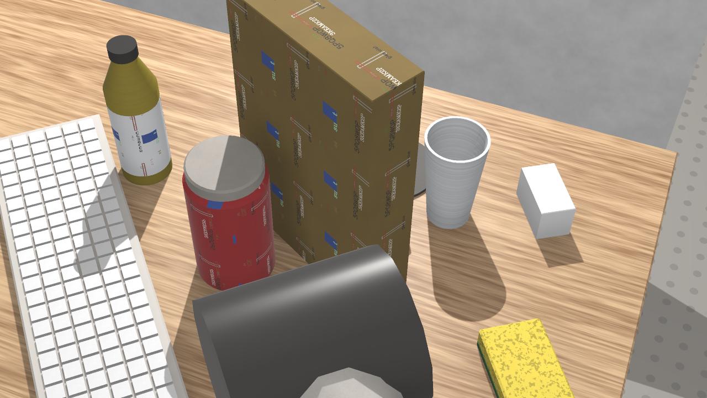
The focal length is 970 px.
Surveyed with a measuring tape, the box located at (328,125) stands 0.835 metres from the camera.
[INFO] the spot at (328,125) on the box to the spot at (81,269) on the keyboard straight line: 0.331 metres
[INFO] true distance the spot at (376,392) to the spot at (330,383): 0.025 metres
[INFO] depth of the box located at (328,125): 0.835 metres
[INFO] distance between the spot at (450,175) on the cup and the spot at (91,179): 0.4 metres
